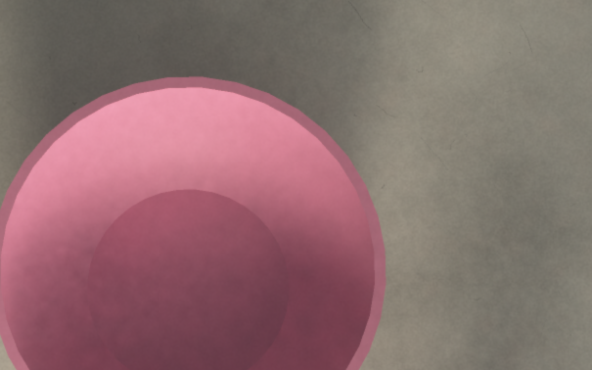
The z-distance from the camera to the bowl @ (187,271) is 1063 millimetres.
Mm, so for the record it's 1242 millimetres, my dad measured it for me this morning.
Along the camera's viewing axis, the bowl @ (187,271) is 1242 millimetres out.
